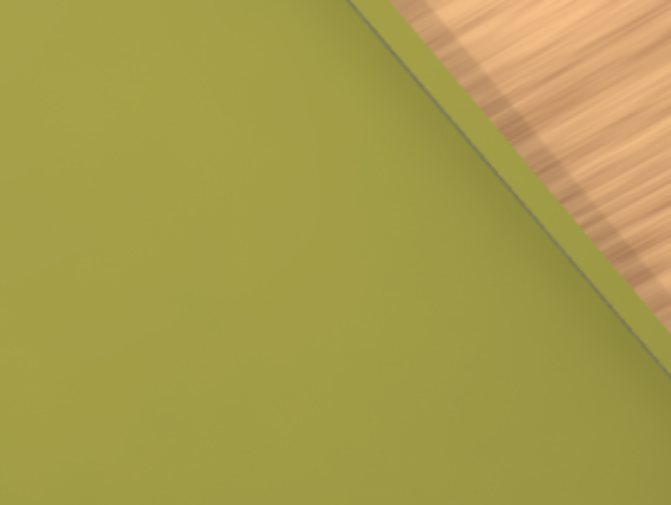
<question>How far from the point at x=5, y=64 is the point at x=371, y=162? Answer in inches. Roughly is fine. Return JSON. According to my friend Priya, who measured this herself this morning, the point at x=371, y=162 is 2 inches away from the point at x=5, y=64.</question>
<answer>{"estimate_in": 2}</answer>
